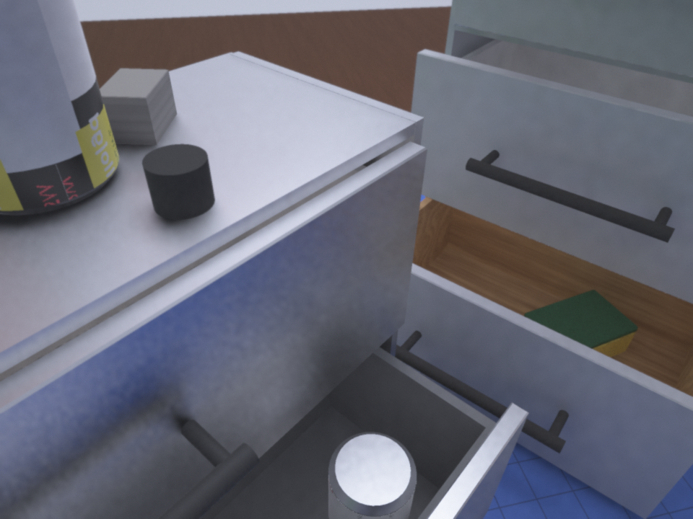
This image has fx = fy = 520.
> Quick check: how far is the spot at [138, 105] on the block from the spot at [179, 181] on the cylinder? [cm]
7.2 cm
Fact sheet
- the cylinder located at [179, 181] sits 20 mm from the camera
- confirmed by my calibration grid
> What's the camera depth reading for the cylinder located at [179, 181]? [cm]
Roughly 20.4 cm. The 20 mm figure must have the wrong number or unit.
